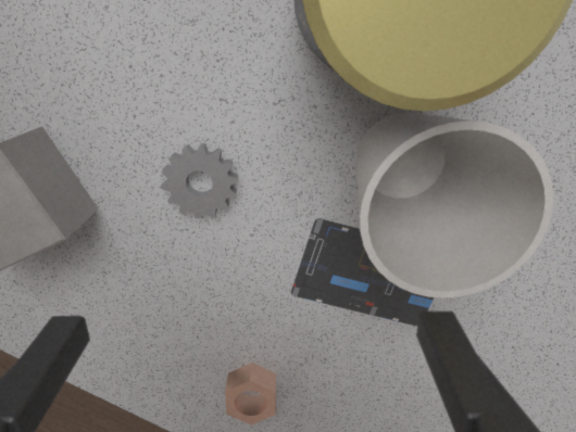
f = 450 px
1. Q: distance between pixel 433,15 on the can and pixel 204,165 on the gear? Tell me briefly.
My estimate is 14.9 cm.
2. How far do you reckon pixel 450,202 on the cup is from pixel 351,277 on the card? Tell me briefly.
approx 7.7 cm
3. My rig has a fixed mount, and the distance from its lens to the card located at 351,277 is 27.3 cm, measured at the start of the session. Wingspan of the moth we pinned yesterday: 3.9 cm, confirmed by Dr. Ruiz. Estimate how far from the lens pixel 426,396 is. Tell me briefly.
Depth: 31 cm.
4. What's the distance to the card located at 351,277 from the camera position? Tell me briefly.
27.3 cm, going by the figure you gave.
